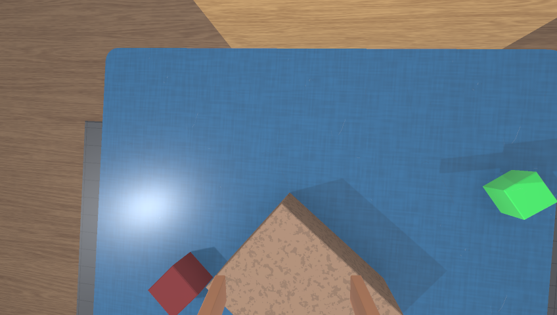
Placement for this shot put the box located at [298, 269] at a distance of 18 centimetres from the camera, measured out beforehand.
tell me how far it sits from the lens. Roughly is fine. 18 centimetres.
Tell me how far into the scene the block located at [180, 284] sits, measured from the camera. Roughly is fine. ~22 centimetres.
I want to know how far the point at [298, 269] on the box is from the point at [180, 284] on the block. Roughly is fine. ~11 centimetres.
